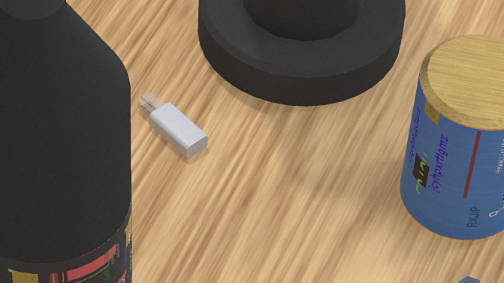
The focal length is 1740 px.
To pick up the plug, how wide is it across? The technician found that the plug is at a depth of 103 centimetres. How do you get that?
Distance from the camera = 103.0 cm (given)
Endpoints: (161, 134), (182, 112)
Span in pixels = √((182 − 161)² + (134 − 112)²) = 30 px
Actual span = distance from the camera × span in pixels / focal length = 103.0 × 30 / 1740 = 1.8 cm
